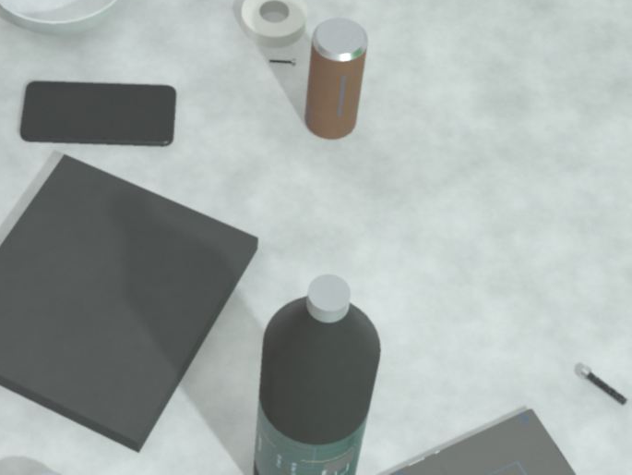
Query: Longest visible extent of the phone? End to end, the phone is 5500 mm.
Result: 5500 mm can't be right. It looks like about 156 mm.
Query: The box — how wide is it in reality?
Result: About 218 mm.
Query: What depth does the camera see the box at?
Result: About 1363 mm.
